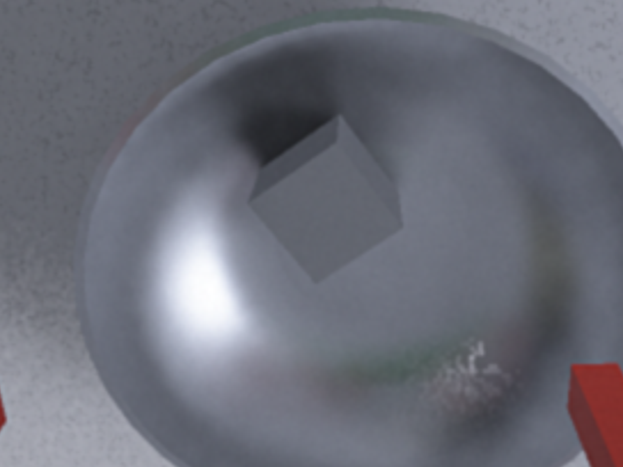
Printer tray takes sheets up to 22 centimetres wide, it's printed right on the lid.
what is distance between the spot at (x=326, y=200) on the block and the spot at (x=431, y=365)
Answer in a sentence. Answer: Taking depth into account, the spot at (x=326, y=200) on the block and the spot at (x=431, y=365) are 8.7 centimetres apart.
